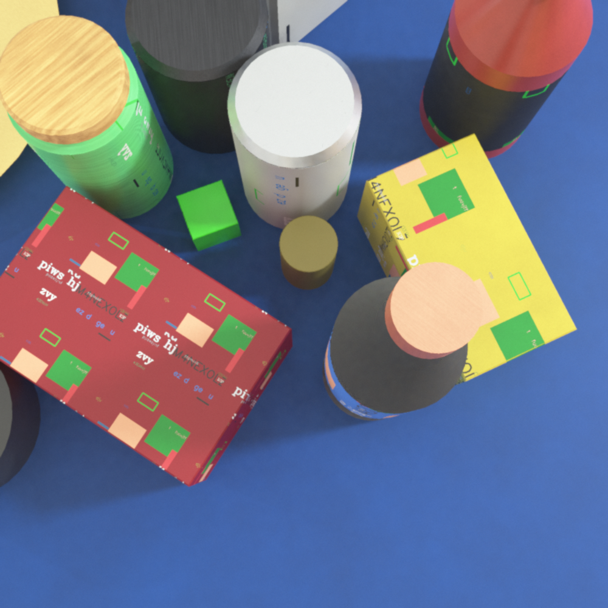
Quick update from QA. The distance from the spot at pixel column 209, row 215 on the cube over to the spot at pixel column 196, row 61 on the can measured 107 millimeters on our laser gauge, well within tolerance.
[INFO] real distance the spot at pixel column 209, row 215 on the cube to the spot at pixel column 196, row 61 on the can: 107 millimeters.
